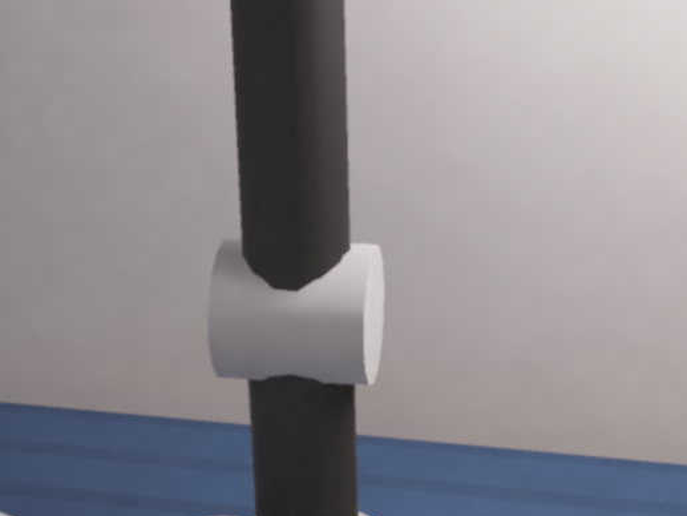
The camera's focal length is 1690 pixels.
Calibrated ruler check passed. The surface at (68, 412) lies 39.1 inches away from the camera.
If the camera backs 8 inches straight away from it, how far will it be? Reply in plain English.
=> Going by the figure you gave, it's 47.1 inches.
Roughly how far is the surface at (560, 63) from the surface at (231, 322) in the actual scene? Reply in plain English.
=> Straight line: 12.5 inches.
